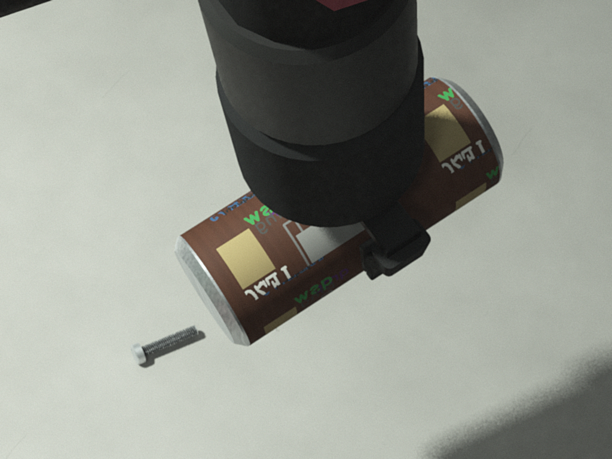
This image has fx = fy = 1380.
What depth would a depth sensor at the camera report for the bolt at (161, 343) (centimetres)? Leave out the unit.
74.3
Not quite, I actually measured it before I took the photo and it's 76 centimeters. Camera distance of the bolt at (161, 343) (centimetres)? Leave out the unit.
76
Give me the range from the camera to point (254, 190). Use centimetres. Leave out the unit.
51.4
